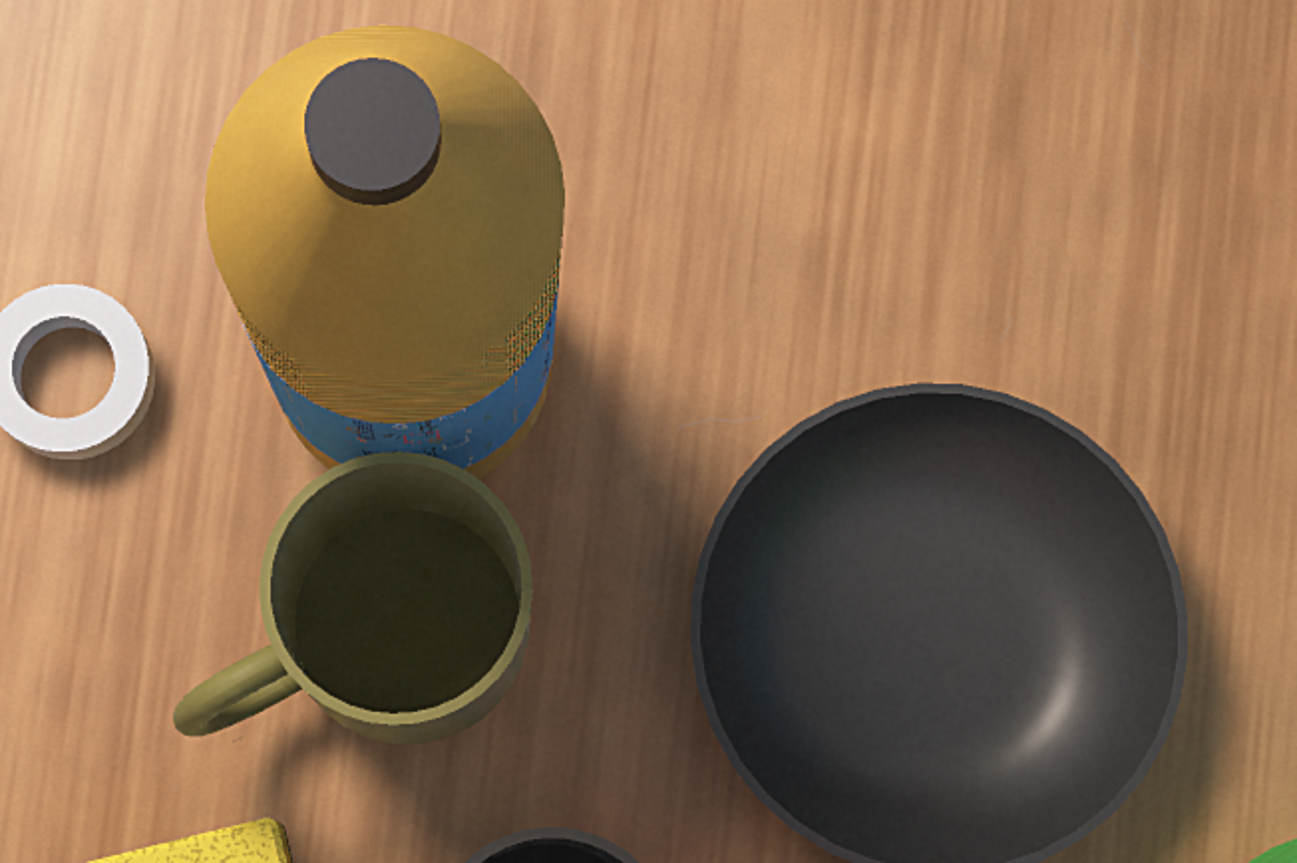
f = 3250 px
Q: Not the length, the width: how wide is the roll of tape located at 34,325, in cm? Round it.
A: 6 cm
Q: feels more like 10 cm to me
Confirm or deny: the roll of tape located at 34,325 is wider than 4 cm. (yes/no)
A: Yes
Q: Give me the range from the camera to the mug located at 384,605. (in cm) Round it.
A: 101 cm
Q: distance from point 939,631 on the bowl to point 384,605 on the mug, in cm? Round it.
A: 17 cm
